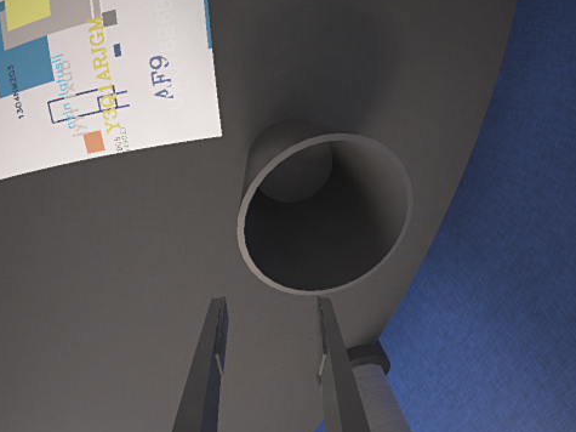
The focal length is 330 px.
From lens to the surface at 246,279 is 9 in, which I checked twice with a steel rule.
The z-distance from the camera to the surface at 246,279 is 9 in.
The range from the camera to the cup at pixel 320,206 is 7.6 in.
